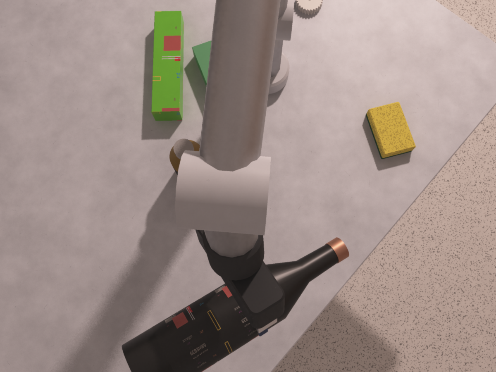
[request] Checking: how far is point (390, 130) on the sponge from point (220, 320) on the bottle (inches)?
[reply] ~18.5 inches
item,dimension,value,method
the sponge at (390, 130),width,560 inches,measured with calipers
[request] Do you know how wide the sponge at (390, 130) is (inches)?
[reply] Roughly 2.5 inches. The 560 inches figure must have the wrong number or unit.
